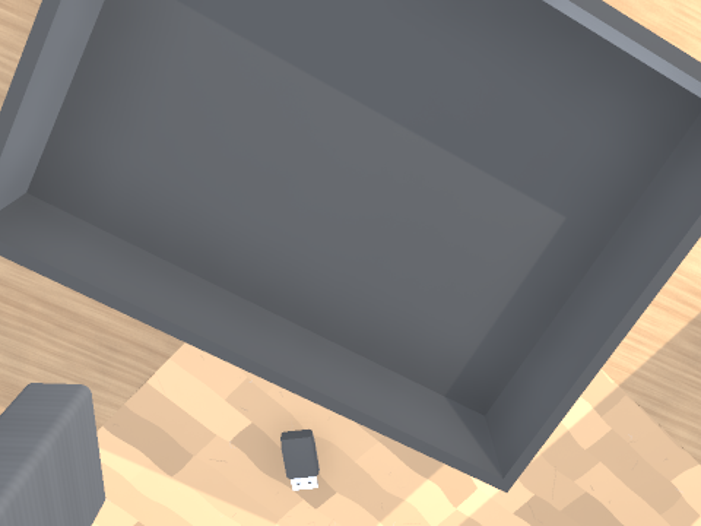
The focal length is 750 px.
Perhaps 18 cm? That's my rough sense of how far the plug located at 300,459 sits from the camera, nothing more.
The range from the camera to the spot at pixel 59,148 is 35 cm.
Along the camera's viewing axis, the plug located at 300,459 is 41 cm out.
